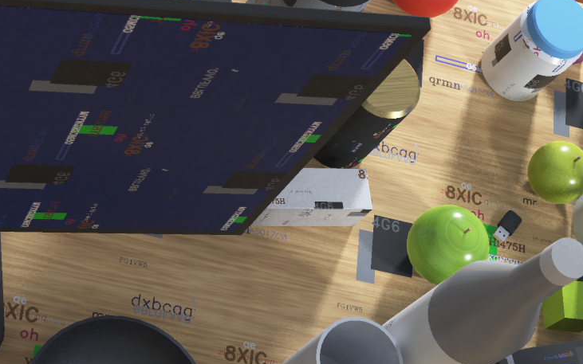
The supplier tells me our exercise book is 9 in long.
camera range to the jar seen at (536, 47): 52.3 in
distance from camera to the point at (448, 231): 49 in
